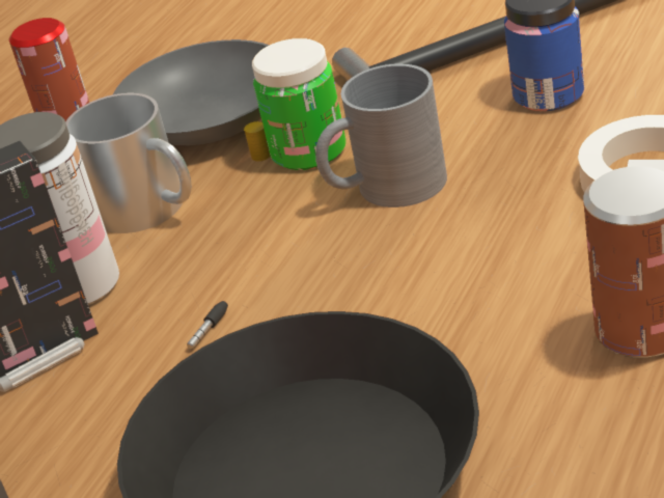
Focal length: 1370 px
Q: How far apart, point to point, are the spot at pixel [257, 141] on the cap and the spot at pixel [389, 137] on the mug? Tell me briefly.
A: Estimated: 173 mm.
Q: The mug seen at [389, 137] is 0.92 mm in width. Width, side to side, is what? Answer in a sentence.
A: It looks closer to 105 mm, so I'd double-check that 0.92 mm.
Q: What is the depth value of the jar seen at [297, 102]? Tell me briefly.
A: About 1188 mm from the camera.
